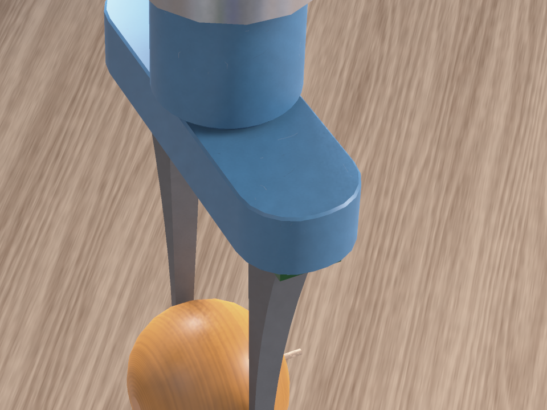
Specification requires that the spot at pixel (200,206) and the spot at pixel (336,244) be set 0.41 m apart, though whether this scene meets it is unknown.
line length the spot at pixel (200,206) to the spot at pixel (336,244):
1.47 m
